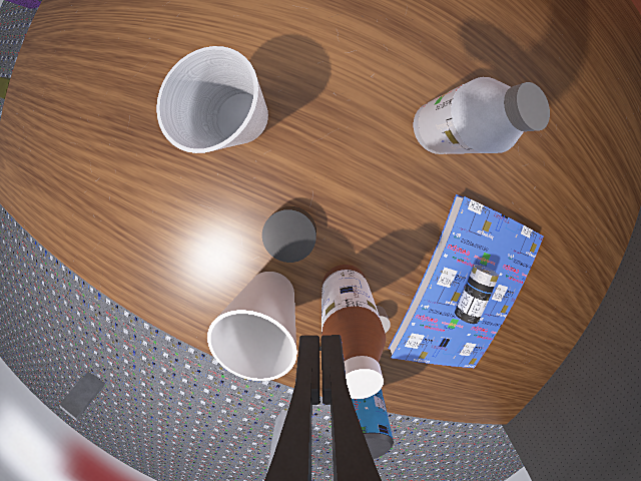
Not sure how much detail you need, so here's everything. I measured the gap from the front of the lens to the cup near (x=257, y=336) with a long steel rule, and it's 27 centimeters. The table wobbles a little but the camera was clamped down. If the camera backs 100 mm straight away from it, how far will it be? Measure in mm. 370
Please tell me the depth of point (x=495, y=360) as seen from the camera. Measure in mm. 348
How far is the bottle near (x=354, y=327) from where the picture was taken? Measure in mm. 188
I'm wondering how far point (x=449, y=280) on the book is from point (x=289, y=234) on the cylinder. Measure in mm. 188
